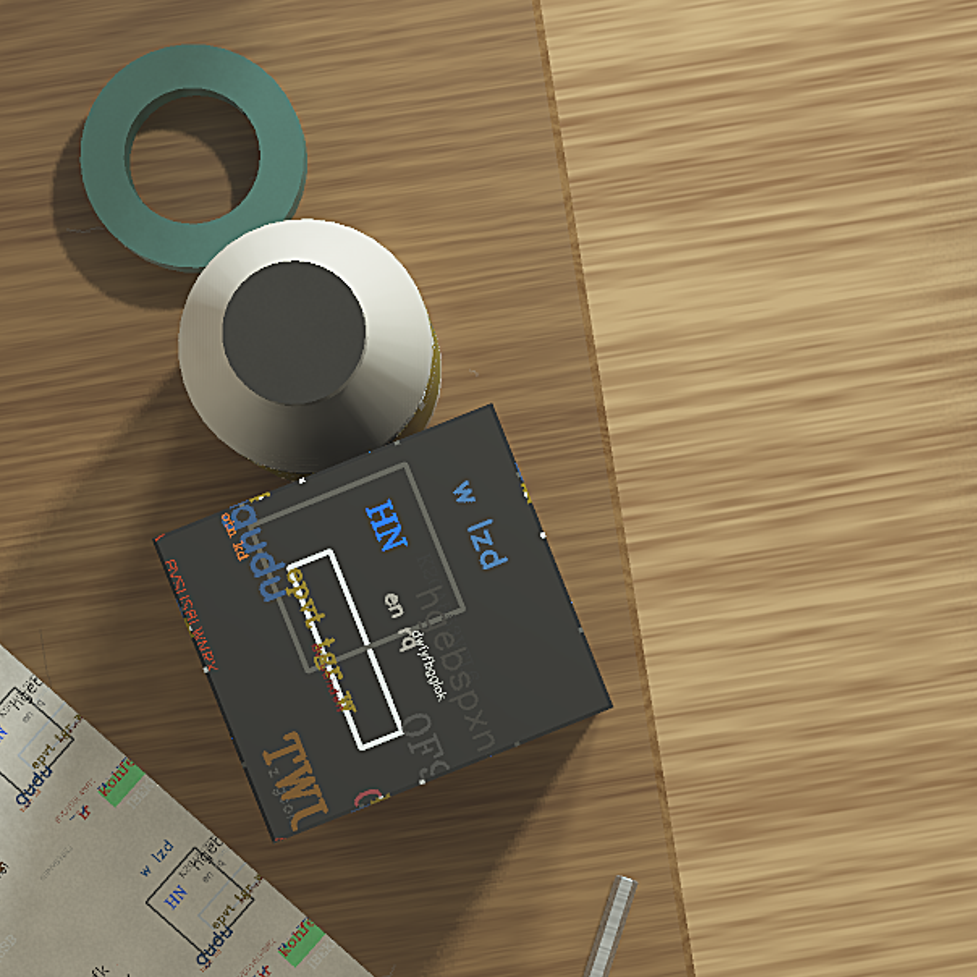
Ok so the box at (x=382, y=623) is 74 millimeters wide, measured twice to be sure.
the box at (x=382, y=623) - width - 74 millimeters.
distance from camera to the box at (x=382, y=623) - 1168 millimeters.
